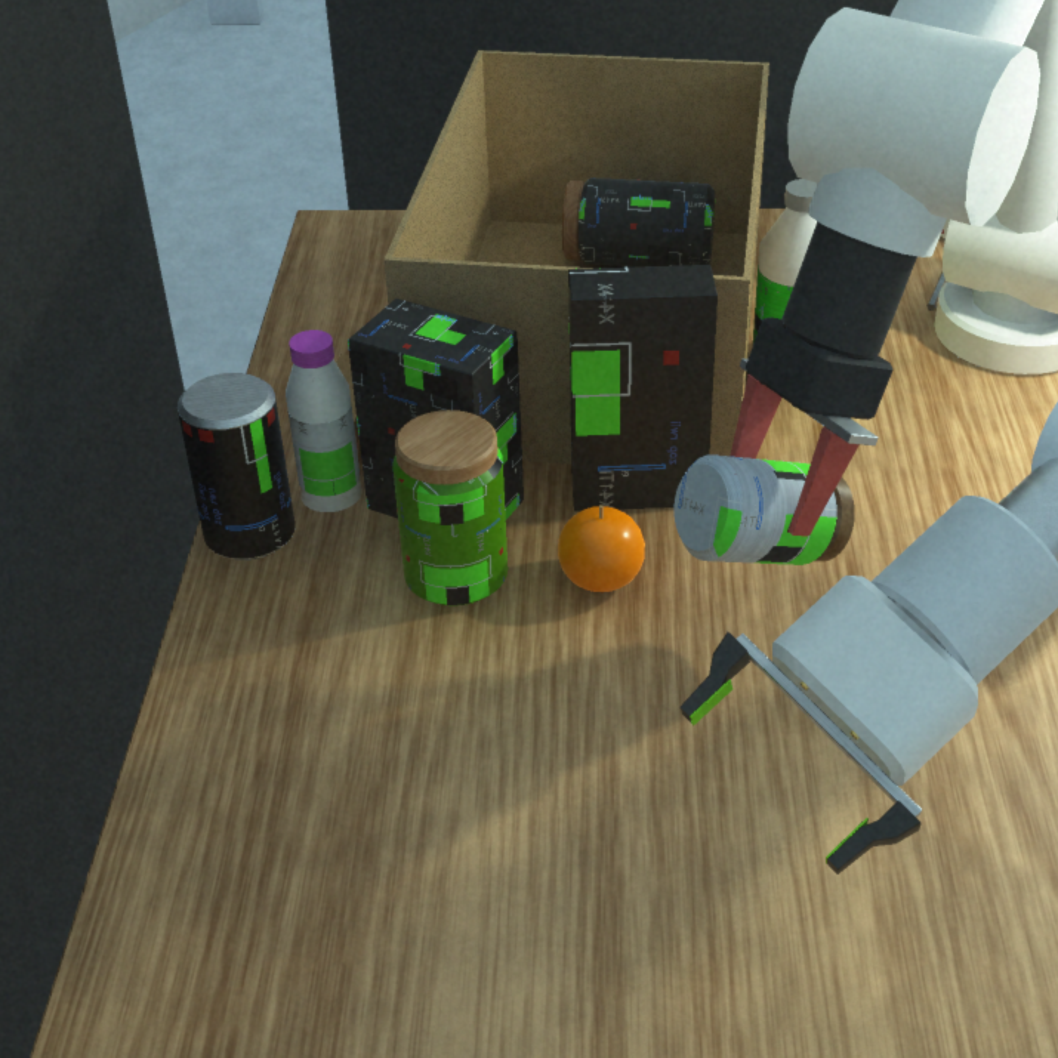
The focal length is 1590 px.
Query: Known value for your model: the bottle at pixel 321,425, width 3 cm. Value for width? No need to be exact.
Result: 3 cm
